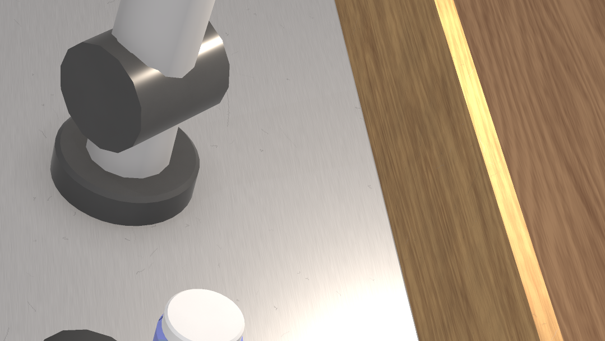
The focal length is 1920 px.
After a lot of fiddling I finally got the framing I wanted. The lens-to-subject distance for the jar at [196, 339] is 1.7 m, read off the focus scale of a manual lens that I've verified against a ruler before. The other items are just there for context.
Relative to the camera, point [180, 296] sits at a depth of 1.74 m.
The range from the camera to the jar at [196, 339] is 1.7 m.
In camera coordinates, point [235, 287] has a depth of 2.01 m.
